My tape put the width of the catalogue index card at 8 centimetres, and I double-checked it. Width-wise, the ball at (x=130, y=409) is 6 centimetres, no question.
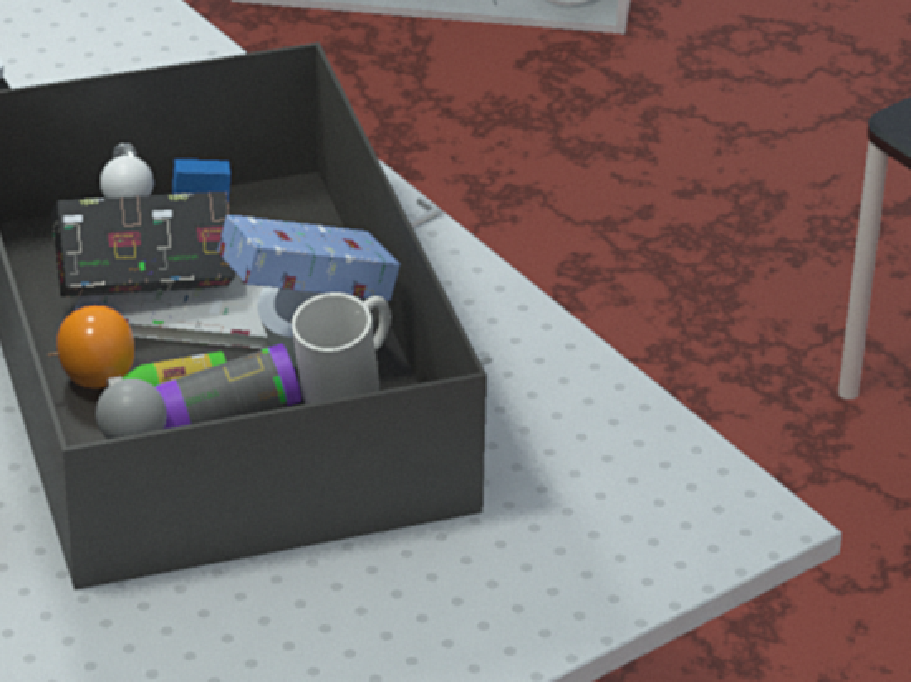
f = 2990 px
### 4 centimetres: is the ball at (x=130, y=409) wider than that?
yep

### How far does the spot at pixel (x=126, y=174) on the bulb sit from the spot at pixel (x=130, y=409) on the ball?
36 centimetres

